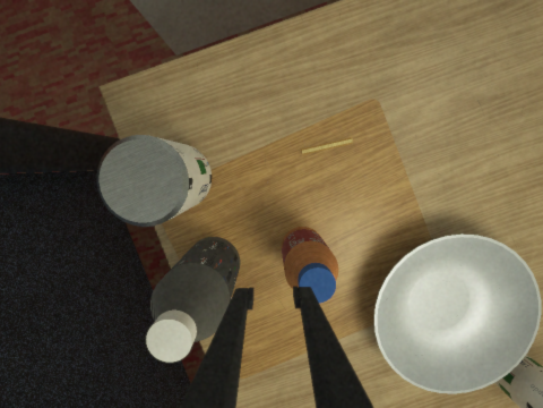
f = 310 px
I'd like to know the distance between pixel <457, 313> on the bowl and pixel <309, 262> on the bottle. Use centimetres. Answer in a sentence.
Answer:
Measured point to point, pixel <457, 313> on the bowl and pixel <309, 262> on the bottle are 23.7 cm apart.
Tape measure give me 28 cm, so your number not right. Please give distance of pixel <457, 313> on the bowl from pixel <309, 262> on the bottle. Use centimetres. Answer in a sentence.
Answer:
Between pixel <457, 313> on the bowl and pixel <309, 262> on the bottle, the distance is 28 cm.
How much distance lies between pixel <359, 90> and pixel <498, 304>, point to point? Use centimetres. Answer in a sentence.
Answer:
The segment joining pixel <359, 90> and pixel <498, 304> has a length of 35.3 cm.
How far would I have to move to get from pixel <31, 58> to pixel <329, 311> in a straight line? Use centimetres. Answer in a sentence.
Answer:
The segment joining pixel <31, 58> and pixel <329, 311> has a length of 135.1 cm.
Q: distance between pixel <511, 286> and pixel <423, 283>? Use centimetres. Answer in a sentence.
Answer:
Measured in 3D, the distance from pixel <511, 286> to pixel <423, 283> is 11.1 cm.
